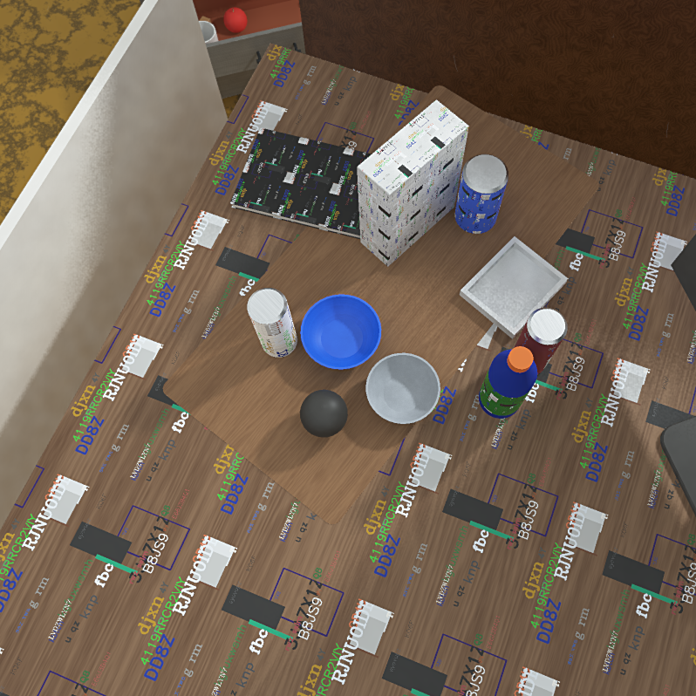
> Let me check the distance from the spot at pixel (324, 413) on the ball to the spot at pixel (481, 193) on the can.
0.383 m
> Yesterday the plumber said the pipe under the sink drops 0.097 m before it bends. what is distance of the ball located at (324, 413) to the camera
0.99 m
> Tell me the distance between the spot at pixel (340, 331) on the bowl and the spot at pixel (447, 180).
0.27 m
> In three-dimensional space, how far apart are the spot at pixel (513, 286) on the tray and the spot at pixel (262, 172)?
0.438 m
